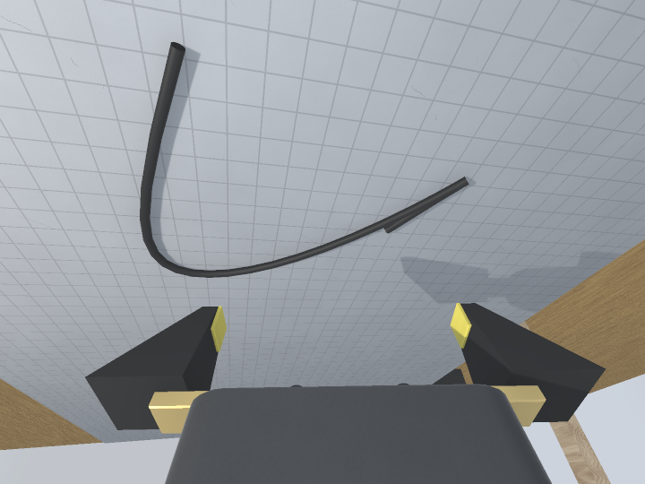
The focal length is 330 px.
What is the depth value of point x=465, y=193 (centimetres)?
23.4 centimetres
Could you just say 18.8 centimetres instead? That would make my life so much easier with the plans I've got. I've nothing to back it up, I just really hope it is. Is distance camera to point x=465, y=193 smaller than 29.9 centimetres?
yes
